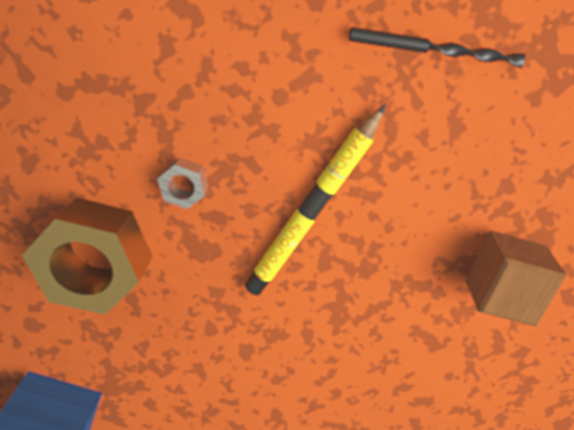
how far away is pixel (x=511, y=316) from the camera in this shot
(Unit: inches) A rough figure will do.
9 inches
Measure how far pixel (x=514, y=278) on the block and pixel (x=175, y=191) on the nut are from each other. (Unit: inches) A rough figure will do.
5 inches
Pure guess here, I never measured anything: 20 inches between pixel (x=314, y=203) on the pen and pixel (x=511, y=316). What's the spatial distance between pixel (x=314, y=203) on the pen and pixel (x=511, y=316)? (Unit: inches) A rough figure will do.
4 inches
